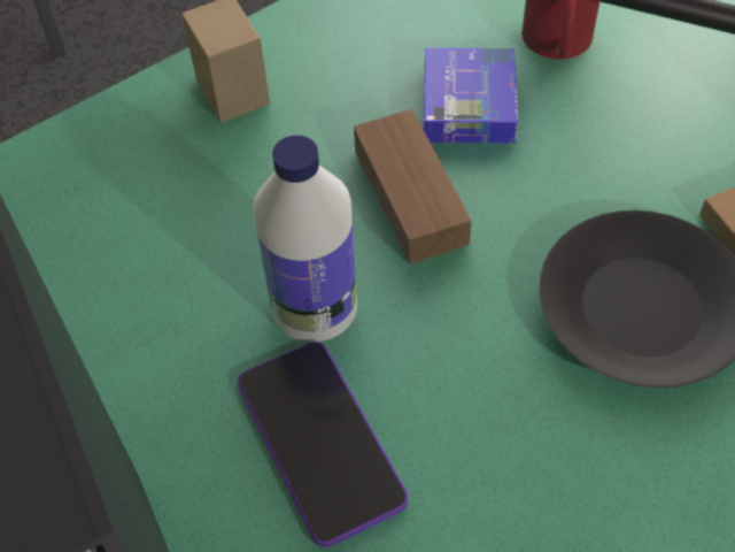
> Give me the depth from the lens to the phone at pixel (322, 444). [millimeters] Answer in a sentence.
I'd estimate 772 millimeters.
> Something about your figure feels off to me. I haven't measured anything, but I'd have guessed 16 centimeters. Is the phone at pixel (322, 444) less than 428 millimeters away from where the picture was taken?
no
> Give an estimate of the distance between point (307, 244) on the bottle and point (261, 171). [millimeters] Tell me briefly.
Estimated: 219 millimeters.
